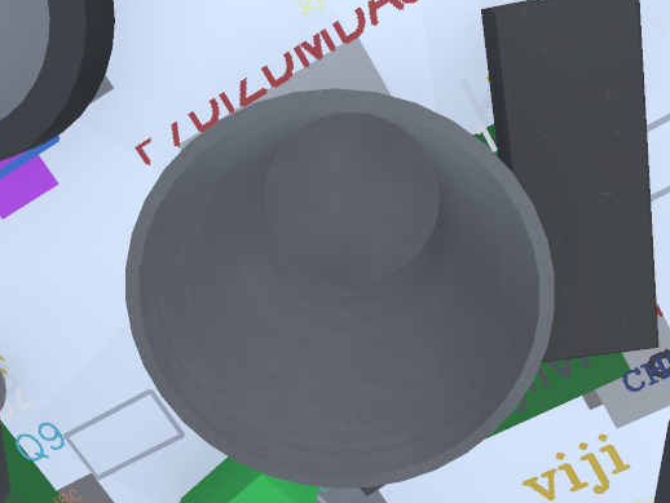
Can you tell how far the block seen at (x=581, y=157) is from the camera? 213 millimetres.
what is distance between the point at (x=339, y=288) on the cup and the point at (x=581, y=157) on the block 86 millimetres.
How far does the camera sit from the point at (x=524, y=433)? 267 millimetres.
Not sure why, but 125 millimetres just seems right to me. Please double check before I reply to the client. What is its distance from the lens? 267 millimetres.
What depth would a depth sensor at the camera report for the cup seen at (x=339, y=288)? 244 millimetres.
